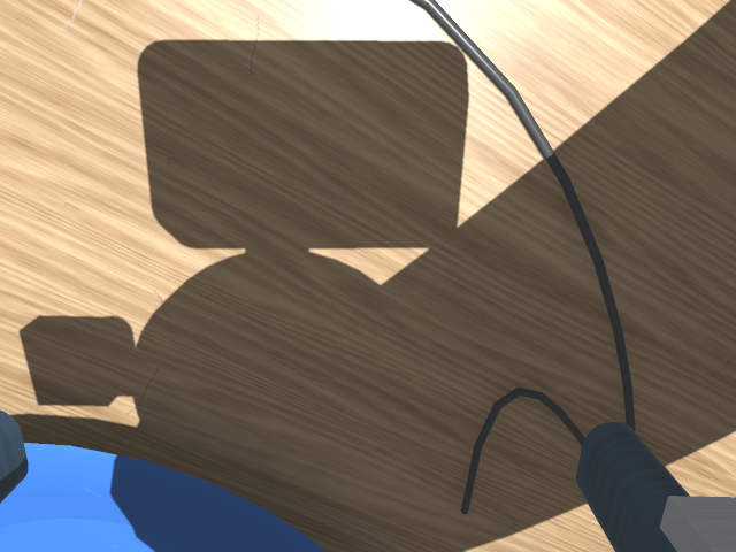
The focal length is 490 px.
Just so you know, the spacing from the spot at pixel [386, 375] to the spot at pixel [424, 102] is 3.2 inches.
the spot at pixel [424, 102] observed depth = 4.8 inches
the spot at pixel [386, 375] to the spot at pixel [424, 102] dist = 3.2 inches
